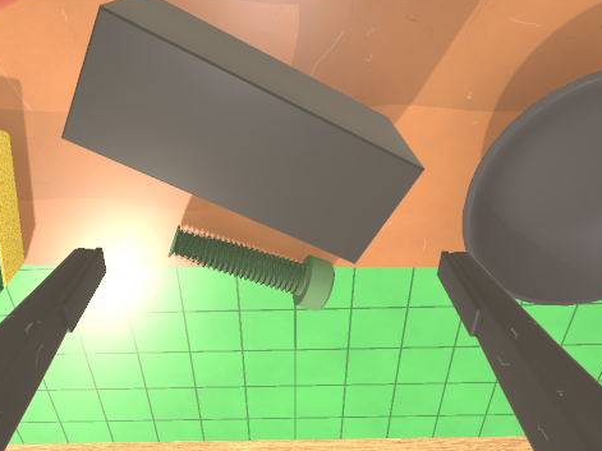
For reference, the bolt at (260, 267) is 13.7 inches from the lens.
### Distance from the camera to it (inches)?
13.7 inches

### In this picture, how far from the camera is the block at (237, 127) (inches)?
~9 inches

